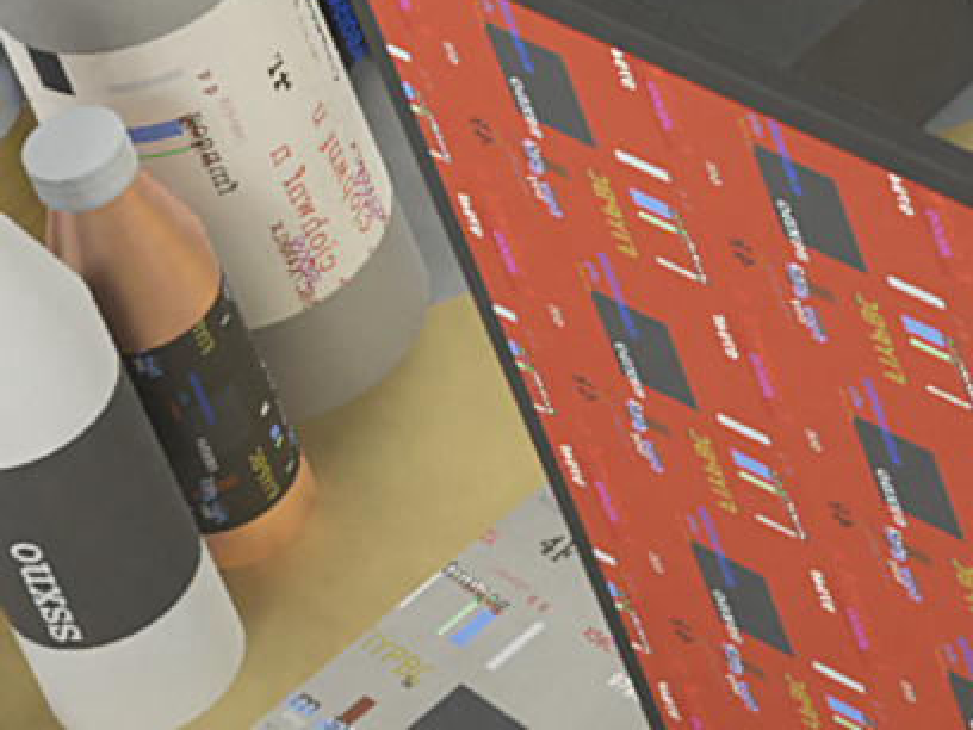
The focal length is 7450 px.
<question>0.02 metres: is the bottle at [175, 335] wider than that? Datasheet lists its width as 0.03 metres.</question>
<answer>yes</answer>
